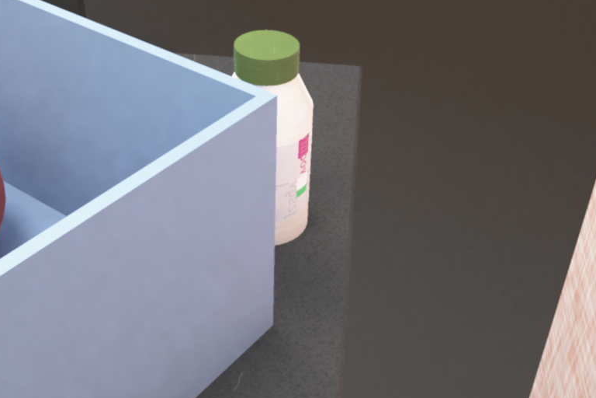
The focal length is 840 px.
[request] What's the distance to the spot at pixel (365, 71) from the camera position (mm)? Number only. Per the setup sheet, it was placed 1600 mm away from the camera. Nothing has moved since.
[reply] 1600
